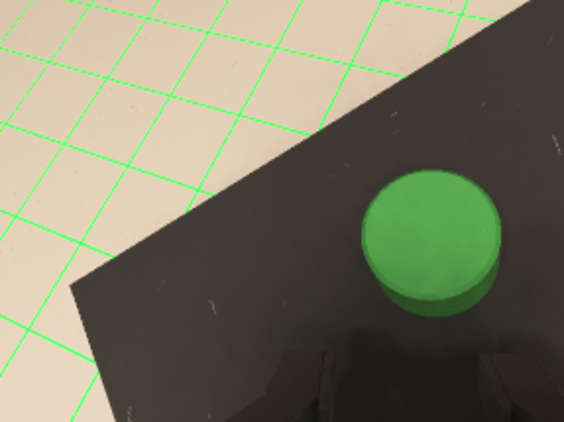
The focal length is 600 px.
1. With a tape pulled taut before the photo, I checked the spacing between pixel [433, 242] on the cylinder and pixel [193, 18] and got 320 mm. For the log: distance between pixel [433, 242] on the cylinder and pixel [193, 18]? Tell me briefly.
I get 320 mm.
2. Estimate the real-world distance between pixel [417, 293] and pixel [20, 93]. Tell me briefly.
386 mm
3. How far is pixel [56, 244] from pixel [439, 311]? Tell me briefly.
It comes to 281 mm.
